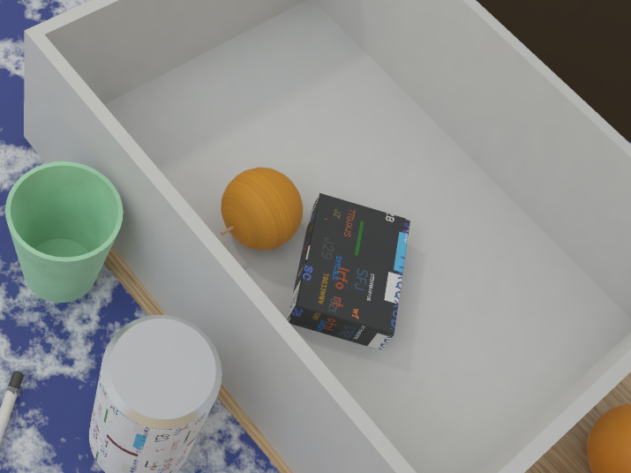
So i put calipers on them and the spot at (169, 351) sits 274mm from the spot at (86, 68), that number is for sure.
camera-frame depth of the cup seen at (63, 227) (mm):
715
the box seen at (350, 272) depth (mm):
742
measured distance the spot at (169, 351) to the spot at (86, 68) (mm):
274
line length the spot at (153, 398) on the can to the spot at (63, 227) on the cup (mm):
216
